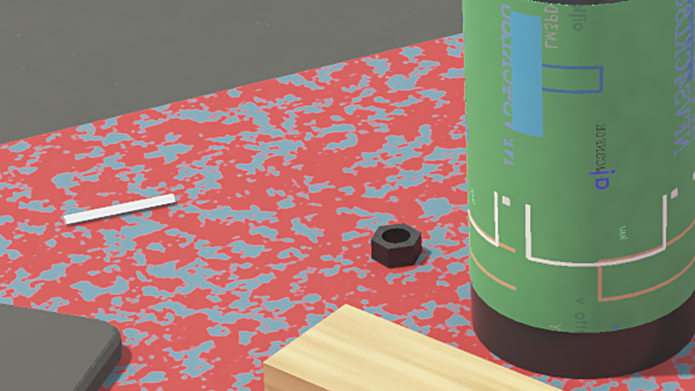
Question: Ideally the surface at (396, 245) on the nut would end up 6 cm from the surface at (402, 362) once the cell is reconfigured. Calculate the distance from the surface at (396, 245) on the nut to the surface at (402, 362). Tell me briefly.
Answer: Straight line: 8 cm.

